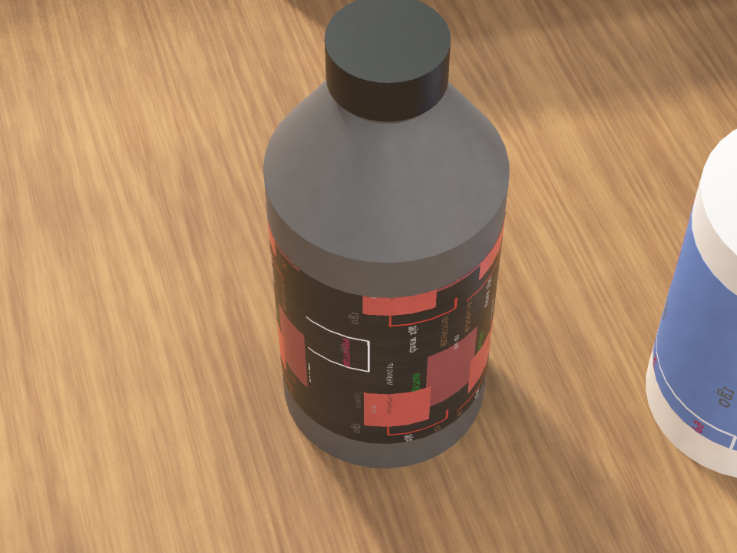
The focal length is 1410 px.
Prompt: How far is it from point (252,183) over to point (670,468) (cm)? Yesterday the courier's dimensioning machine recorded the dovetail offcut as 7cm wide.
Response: 18cm

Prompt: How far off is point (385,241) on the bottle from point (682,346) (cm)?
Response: 11cm

